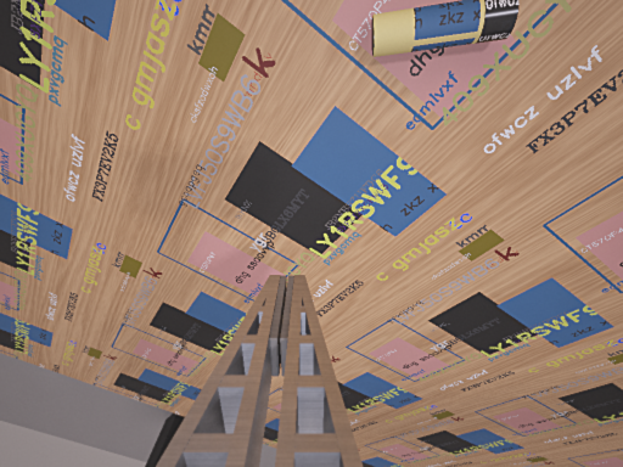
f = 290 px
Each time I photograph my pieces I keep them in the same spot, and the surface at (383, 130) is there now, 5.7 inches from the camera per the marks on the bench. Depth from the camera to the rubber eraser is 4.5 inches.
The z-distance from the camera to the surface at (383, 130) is 5.7 inches.
